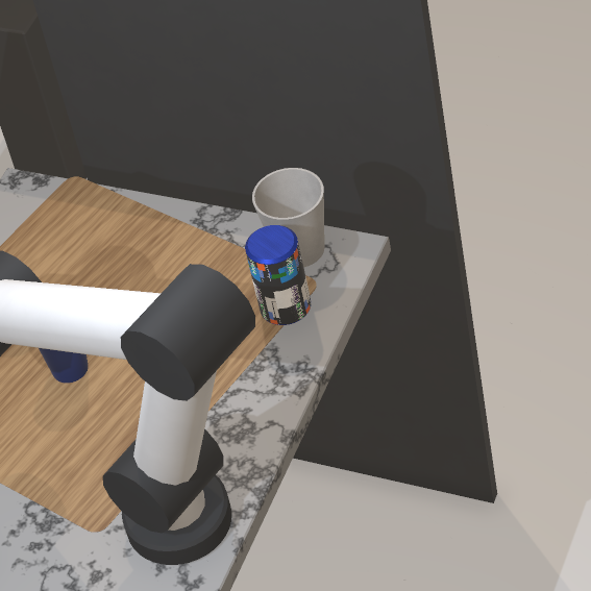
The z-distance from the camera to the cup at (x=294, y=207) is 290 cm.
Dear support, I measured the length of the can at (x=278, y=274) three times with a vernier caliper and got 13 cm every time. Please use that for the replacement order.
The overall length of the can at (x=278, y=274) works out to 13 cm.
